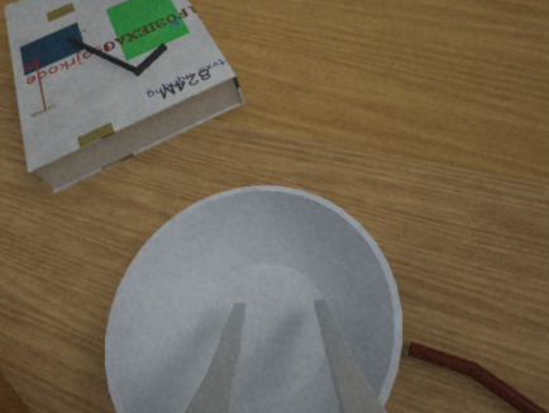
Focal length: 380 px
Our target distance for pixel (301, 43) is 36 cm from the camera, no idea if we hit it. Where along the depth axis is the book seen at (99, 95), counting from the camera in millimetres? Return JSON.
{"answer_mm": 258}

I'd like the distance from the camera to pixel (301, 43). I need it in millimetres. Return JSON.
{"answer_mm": 288}

